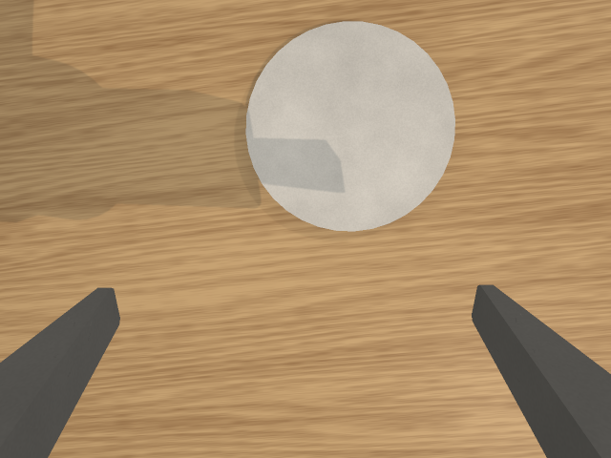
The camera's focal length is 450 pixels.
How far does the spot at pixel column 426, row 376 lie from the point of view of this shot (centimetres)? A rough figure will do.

Along the camera's viewing axis, the spot at pixel column 426, row 376 is 22 cm out.

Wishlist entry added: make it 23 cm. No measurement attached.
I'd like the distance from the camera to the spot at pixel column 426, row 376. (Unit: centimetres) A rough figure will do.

The camera sees the spot at pixel column 426, row 376 at a depth of 22 cm.

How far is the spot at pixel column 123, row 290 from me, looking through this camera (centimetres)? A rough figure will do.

The z-distance from the camera to the spot at pixel column 123, row 290 is 23 cm.

